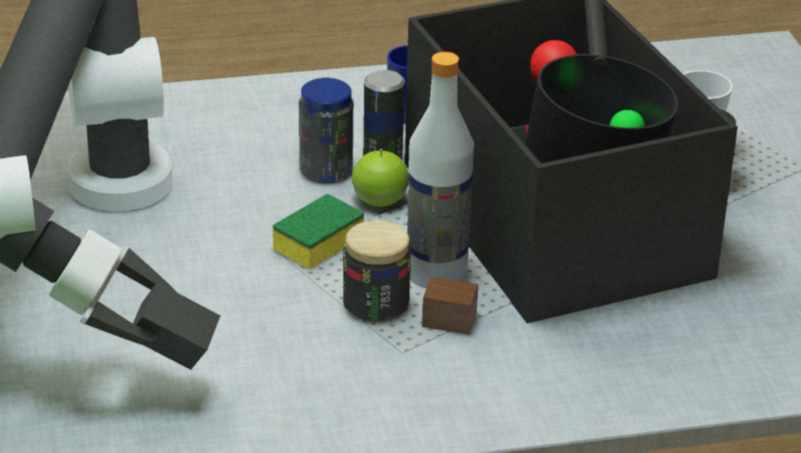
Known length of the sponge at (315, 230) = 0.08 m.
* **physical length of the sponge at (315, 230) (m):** 0.08
